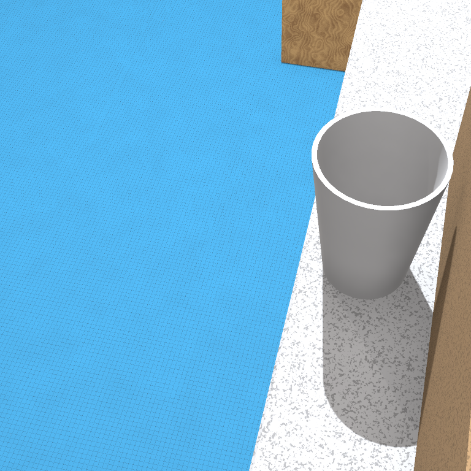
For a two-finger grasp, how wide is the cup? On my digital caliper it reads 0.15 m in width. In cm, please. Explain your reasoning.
True size ≈ 15.0 cm (from the question)
No estimate is needed, so the answer is 15.0 cm.
